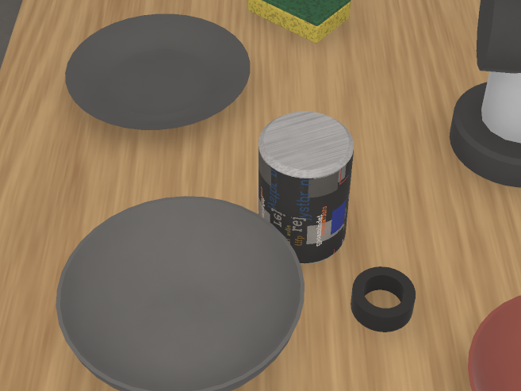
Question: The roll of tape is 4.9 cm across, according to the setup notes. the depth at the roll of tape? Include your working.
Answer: Actual span = 4.9 cm, as given
Edges: (351, 293), (413, 305)
Apparent span = √((413 - 351)² + (305 - 293)²) = 63 px
Focal length ≈ 920 px
Distance = focal length × actual span / apparent span = 920 × 4.9 / 63 = 71.6 cm
